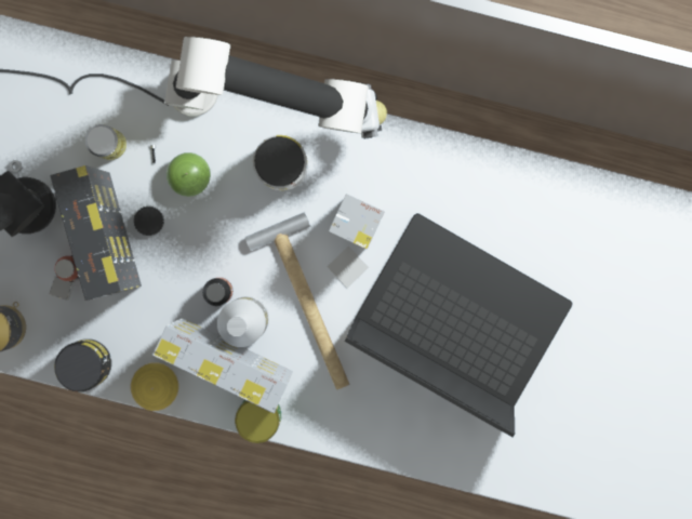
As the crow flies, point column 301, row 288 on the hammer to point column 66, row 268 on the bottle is 0.39 m.
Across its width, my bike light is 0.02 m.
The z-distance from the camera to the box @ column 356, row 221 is 2.99 m.
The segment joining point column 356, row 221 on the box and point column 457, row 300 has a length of 0.29 m.
